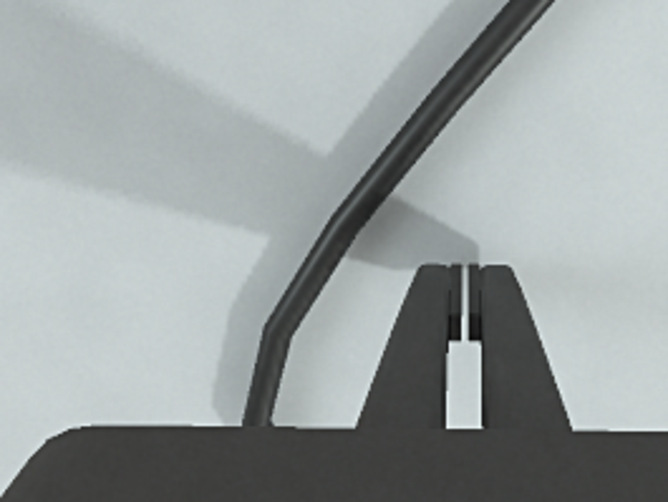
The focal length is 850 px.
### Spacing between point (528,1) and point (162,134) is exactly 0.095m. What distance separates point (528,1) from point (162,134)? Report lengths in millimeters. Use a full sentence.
In the real scene, point (528,1) and point (162,134) are separated by 95 mm, point to point.

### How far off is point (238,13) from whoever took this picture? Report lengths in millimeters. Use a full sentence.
Point (238,13) is at a depth of 203 mm.

